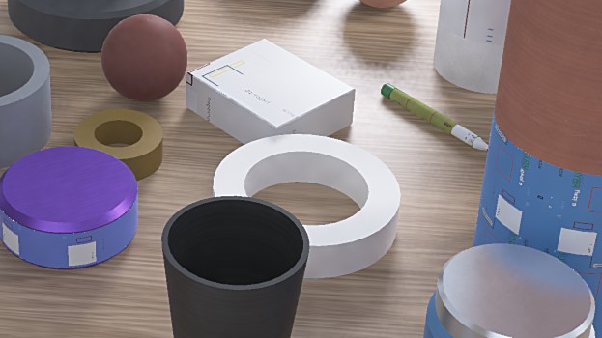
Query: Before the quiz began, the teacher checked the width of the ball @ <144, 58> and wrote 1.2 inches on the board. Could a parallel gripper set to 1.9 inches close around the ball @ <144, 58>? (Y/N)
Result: Y
